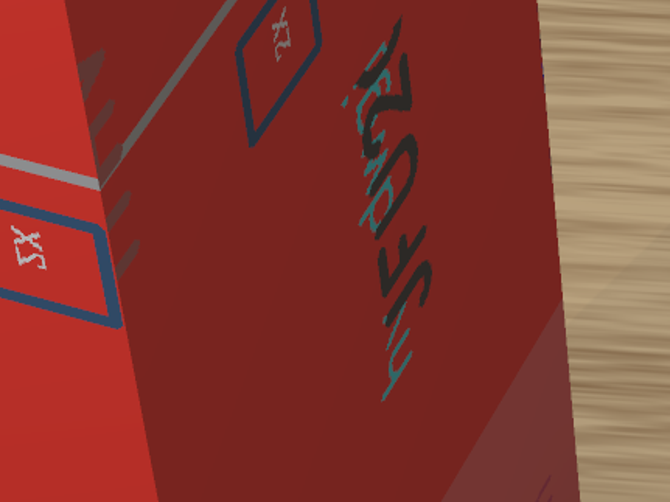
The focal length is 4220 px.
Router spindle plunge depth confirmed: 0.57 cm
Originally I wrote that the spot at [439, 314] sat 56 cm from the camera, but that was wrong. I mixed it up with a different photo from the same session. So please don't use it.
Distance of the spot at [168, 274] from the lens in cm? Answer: 37 cm, roughly.
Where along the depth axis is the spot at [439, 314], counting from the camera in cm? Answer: It's about 43 cm away.
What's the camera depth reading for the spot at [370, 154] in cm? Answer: Somewhere near 40 cm.
